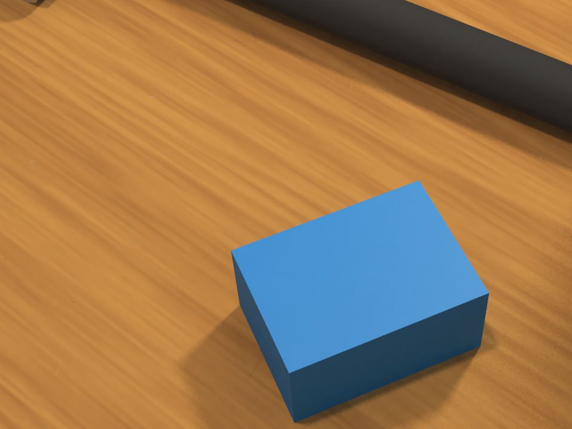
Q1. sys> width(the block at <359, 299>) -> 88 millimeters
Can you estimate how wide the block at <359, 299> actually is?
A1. 88 millimeters

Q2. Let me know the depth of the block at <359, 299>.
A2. 441 millimeters

